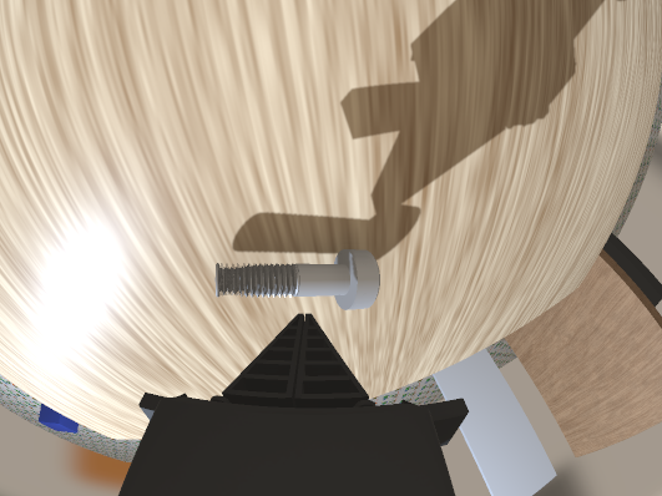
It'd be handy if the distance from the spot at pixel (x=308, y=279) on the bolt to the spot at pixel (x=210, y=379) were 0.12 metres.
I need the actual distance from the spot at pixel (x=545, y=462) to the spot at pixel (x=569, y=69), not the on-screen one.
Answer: 2.33 metres
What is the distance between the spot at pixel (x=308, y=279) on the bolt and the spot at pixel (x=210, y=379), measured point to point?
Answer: 0.152 metres
